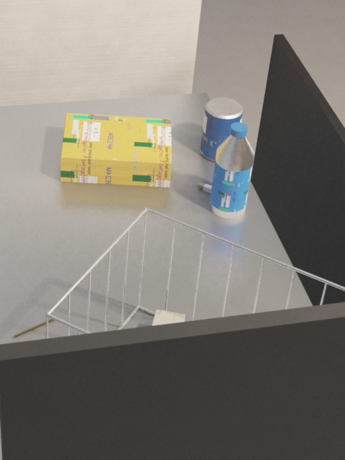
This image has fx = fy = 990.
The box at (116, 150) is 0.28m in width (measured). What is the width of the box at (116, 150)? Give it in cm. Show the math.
True size ≈ 28.0 cm (given)
So the width is 28.0 cm.
